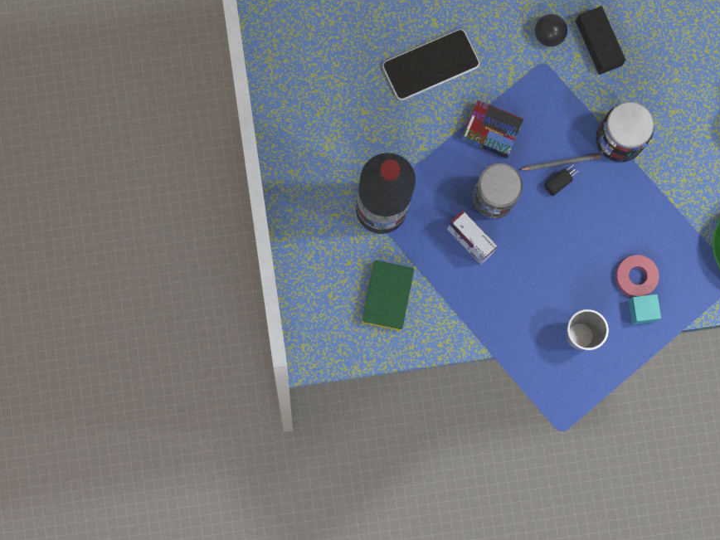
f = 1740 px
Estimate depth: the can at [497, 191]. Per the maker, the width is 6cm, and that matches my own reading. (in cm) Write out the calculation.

Real size = 6.0 cm (your figure)
Endpoints: (478, 181), (517, 201)
Size in the image = √((517 − 478)² + (201 − 181)²) = 44 px
Distance from the camera = focal length × real size ÷ size in the image = 1740 × 6.0 ÷ 44 = 237.3 cm
